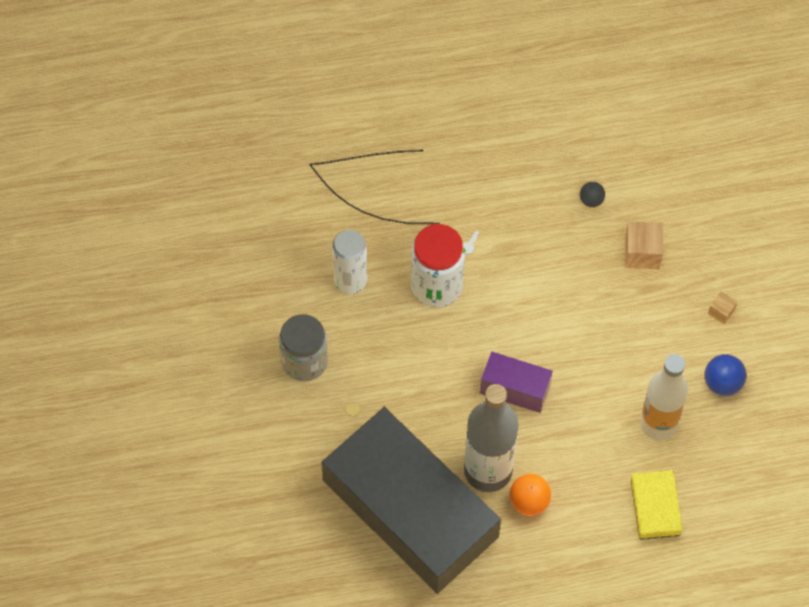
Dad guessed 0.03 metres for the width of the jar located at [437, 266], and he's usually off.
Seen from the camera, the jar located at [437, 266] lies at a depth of 3.63 metres.
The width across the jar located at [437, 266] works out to 0.08 metres.
